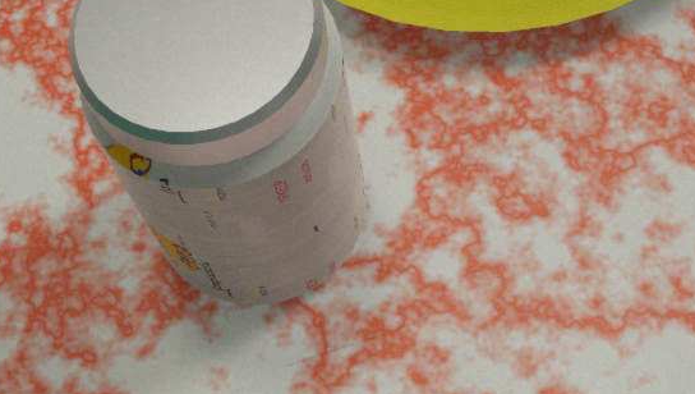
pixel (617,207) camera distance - 0.372 m
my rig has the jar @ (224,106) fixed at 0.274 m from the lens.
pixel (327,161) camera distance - 0.31 m
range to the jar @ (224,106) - 0.274 m
